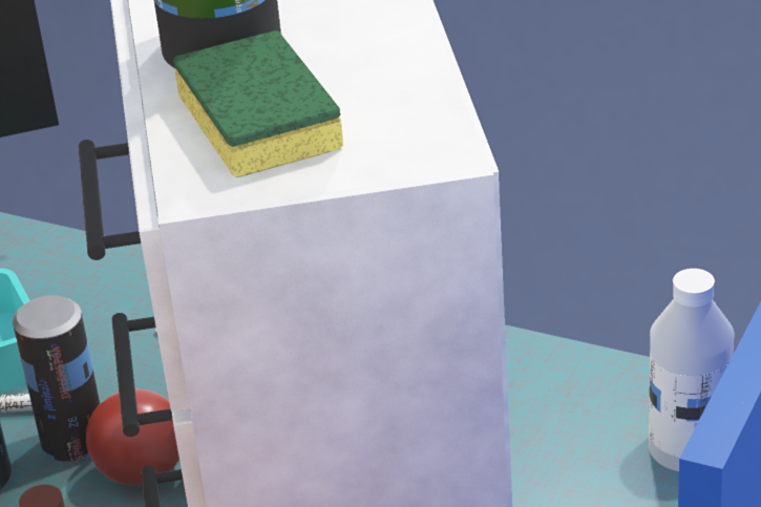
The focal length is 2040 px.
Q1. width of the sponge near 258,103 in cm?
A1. 7.6cm

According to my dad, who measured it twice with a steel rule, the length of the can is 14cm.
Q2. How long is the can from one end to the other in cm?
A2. 14cm

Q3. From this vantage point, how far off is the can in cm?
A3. 158cm

